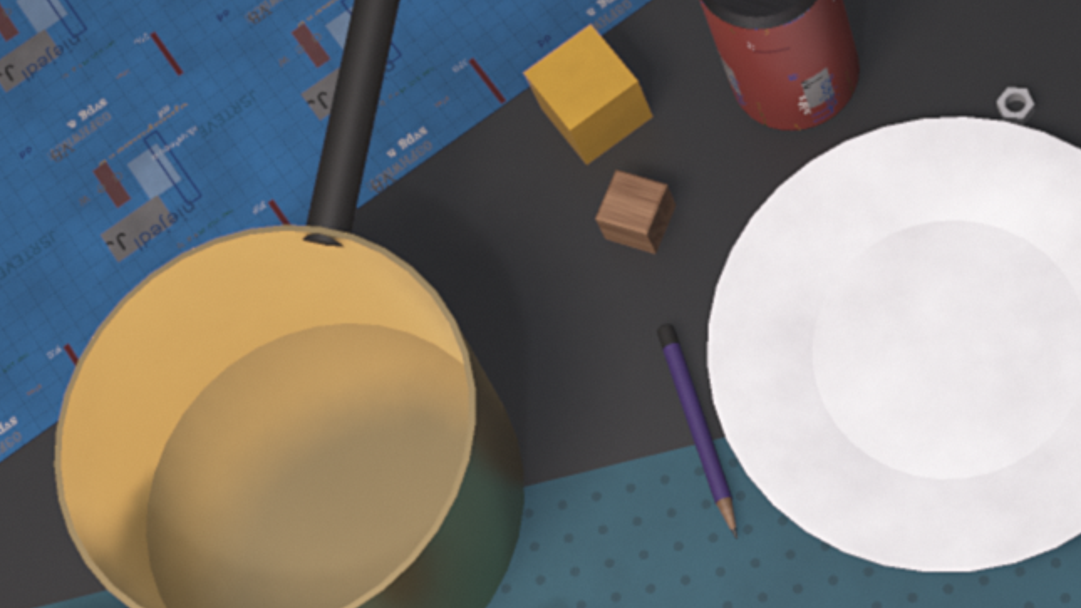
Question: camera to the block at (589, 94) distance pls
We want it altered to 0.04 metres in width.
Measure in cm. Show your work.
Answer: Physical span ≈ 4.6 cm
Edge pixels: (551, 121), (626, 67)
Apparent span = √((626 - 551)² + (121 - 67)²) = 92 px
Focal length ≈ 2990 px
Depth = focal length × physical span / apparent span = 2990 × 4.6 / 92 = 149.5 cm
